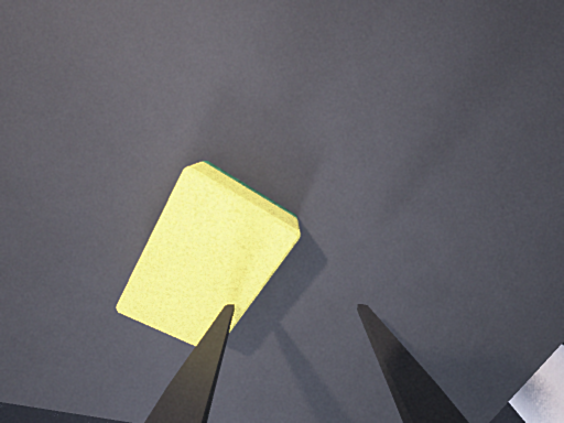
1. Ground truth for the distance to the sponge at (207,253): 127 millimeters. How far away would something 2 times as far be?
That would be 254 millimeters.
